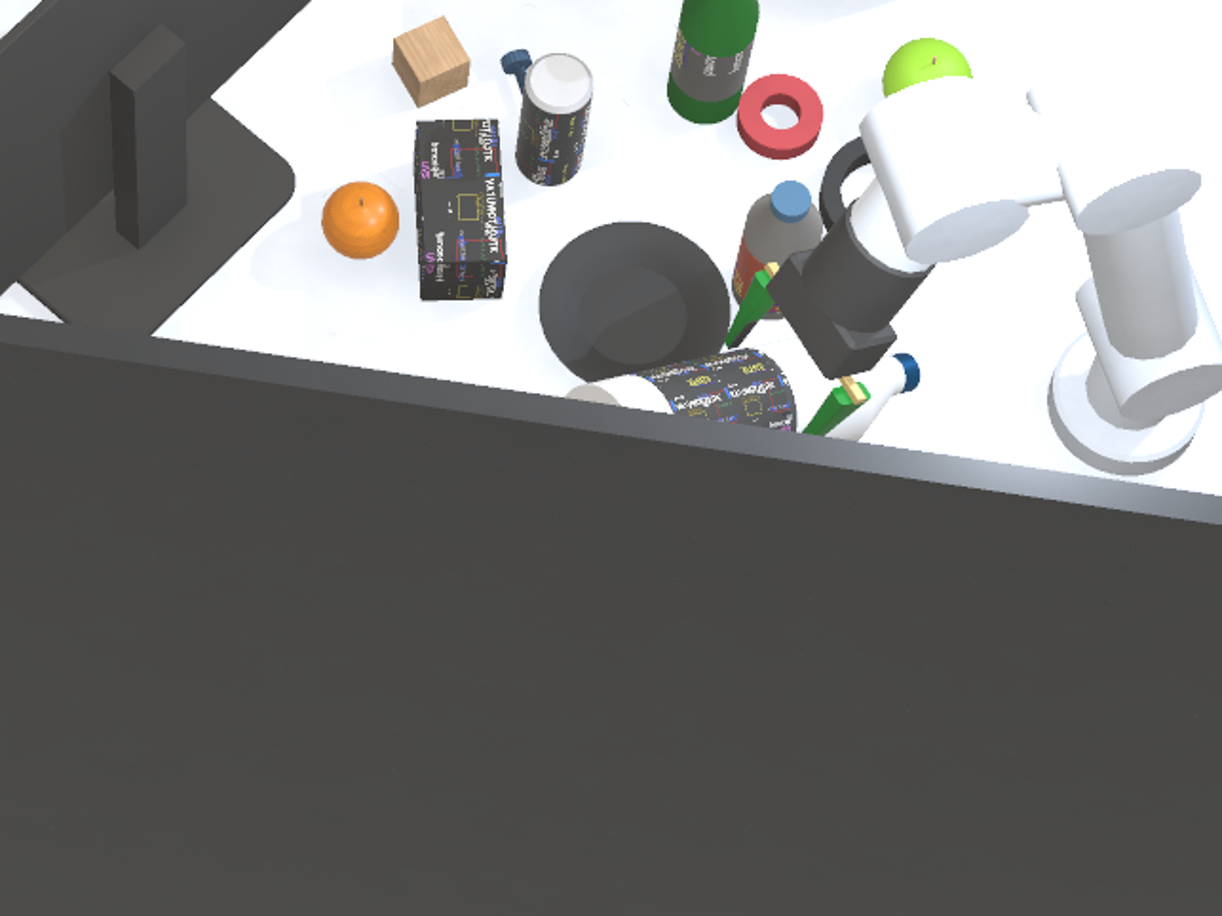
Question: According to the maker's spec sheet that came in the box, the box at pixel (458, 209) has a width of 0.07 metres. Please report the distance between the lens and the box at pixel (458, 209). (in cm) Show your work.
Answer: Actual span ≈ 7.0 cm (given)
Opposite edges: (417, 211), (503, 207)
Span in pixels = √((503 − 417)² + (211 − 207)²) = 86 px
Focal length ≈ 4710 px
Distance = focal length × actual span / span in pixels = 4710 × 7.0 / 86 = 383.4 cm
